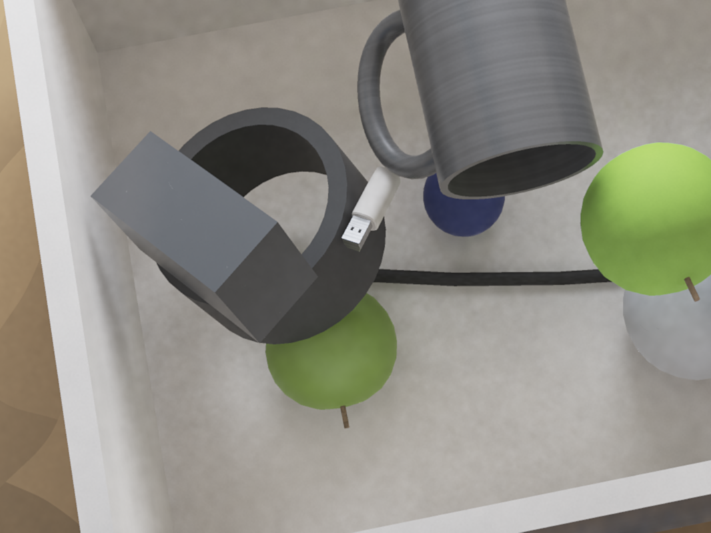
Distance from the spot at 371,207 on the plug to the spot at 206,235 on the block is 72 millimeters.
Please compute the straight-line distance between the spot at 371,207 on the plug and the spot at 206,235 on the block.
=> 72 millimeters
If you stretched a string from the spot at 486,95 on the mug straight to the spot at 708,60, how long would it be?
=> 215 millimeters
